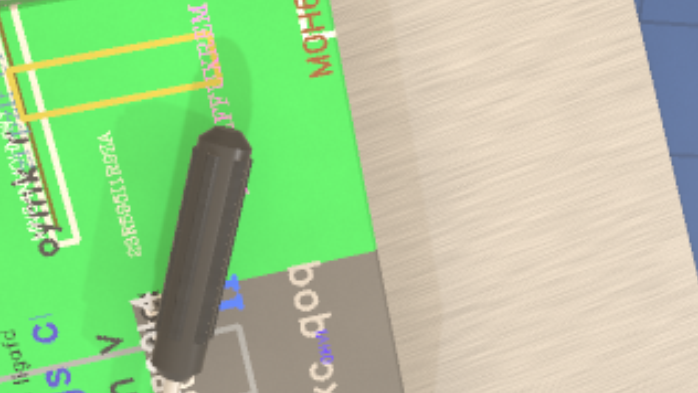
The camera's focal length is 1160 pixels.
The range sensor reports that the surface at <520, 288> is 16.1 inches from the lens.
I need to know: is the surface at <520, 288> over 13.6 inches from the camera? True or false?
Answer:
true
